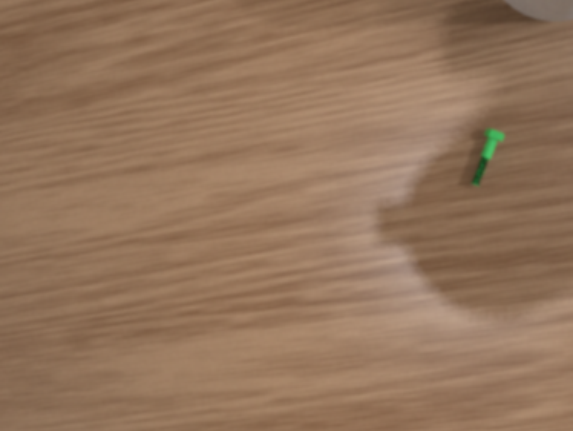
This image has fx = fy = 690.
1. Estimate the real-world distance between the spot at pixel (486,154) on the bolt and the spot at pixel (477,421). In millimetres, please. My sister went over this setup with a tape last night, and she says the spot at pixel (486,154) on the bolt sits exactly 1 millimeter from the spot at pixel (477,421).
I think there's been a mix-up: it looks like 132 millimeters, not 1 millimeter.
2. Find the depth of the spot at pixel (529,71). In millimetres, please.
314 millimeters
